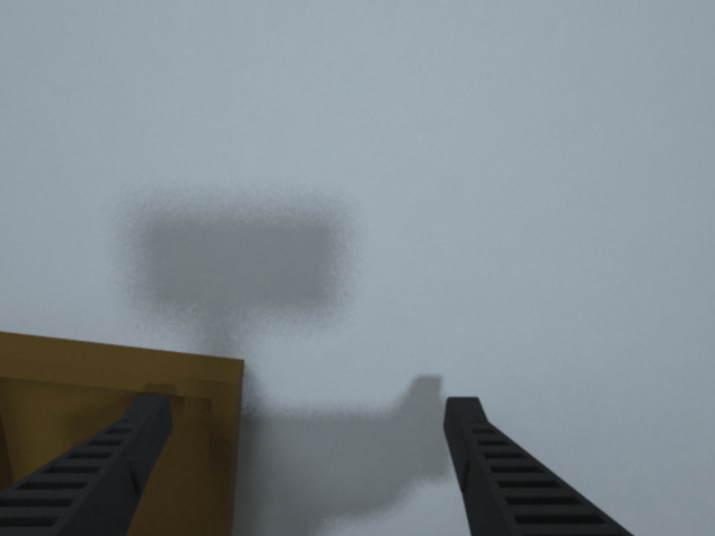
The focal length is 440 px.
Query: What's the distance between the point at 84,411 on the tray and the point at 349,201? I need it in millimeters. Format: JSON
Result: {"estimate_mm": 122}
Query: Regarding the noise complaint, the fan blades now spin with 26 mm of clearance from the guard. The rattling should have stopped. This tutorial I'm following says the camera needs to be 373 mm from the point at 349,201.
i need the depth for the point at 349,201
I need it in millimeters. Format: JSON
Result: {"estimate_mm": 135}
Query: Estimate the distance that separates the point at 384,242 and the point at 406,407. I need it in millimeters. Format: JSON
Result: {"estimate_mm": 67}
